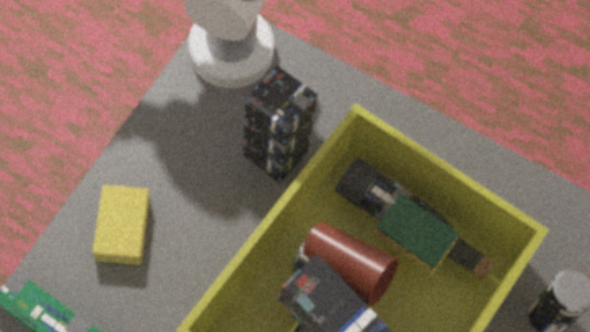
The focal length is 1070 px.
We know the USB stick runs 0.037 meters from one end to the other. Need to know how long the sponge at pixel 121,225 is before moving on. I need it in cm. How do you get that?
Distance ≈ 149.0 cm
Opposite edges: (116, 263), (126, 188)
Span in pixels = √((126 - 116)² + (263 - 188)²) = 76 px
Actual span = distance · span in pixels / focal length = 149.0 · 76 / 1070 = 10.6 cm
